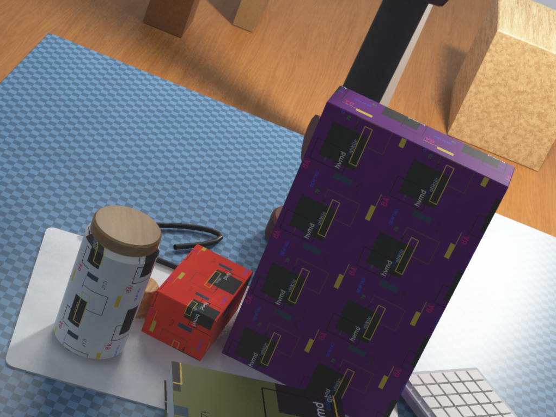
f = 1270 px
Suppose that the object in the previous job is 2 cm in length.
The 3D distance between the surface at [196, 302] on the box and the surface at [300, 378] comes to 14 cm.
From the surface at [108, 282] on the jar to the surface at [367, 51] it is 44 cm.
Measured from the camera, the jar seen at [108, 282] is 126 cm away.
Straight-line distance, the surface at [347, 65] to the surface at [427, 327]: 309 cm.
